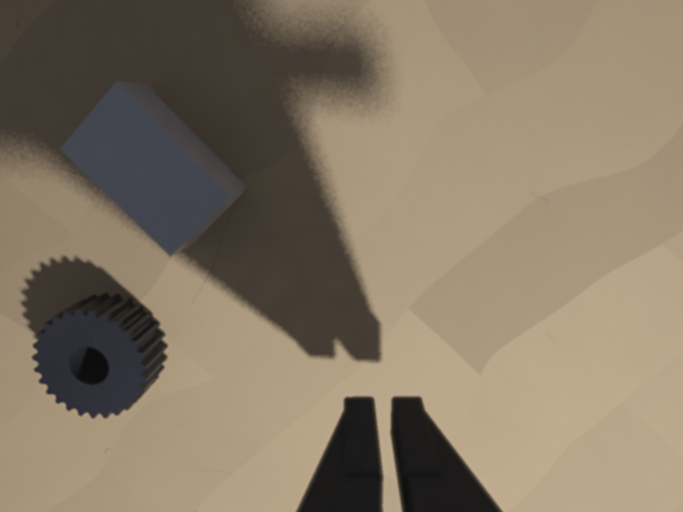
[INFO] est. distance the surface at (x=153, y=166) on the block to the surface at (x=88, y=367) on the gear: 6 centimetres
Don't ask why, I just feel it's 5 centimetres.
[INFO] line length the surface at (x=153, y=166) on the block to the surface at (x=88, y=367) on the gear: 6 centimetres
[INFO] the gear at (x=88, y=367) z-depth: 14 centimetres
